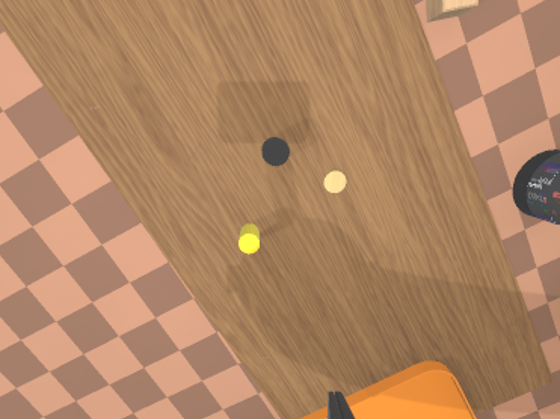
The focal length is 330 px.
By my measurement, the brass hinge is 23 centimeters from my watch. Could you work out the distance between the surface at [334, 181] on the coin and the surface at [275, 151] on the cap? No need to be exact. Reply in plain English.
The Euclidean distance from the surface at [334, 181] on the coin to the surface at [275, 151] on the cap measures 6 centimeters.
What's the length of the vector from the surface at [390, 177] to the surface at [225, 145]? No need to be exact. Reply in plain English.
Measured in 3D, the distance from the surface at [390, 177] to the surface at [225, 145] is 14 centimeters.
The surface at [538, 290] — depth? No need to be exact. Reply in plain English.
The distance from the camera to the surface at [538, 290] is 31 centimeters.
